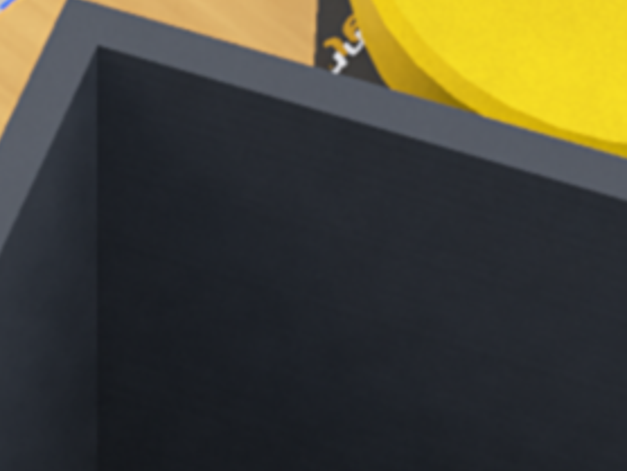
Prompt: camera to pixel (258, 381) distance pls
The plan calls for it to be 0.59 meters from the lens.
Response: Estimated at 0.686 meters.

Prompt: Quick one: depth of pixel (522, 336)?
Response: Approximately 0.658 meters.

